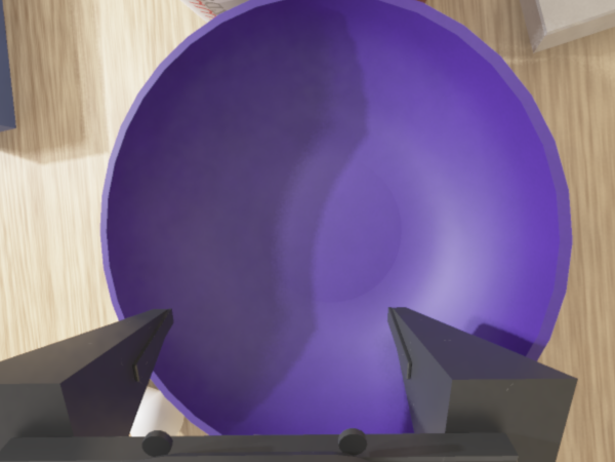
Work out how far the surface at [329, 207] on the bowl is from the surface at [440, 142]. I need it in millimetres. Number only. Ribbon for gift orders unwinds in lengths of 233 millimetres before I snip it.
51
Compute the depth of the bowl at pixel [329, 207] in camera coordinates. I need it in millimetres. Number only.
164
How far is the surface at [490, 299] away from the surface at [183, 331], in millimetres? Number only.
118
